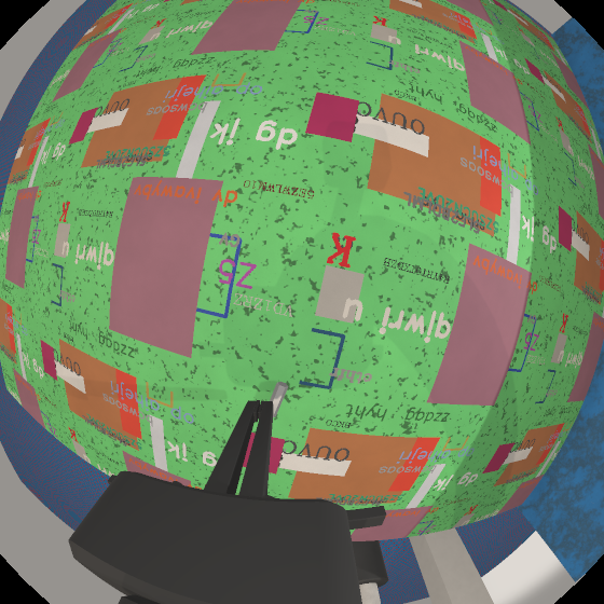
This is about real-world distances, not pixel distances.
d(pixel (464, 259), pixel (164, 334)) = 252 mm
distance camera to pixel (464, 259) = 167 mm
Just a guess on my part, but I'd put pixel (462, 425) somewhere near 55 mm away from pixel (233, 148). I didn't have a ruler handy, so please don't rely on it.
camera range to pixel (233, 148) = 159 mm
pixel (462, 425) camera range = 185 mm
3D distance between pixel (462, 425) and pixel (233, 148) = 323 mm
